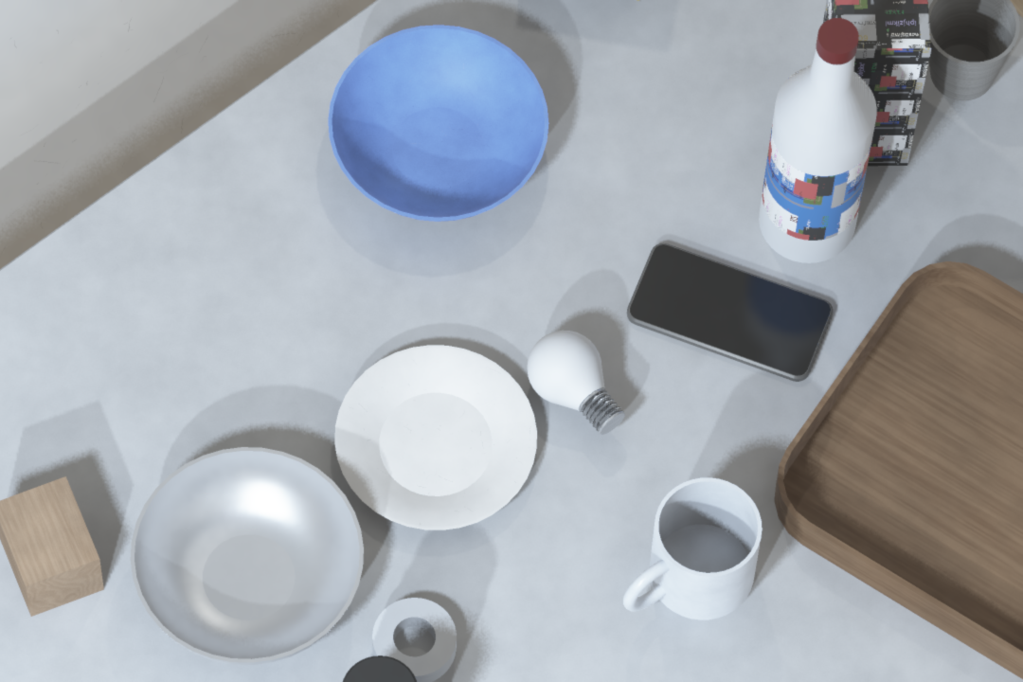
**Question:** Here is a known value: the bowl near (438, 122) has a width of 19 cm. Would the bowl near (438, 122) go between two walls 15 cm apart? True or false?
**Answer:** false

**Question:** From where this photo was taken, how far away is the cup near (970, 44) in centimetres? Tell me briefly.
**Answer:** Depth: 443 cm.

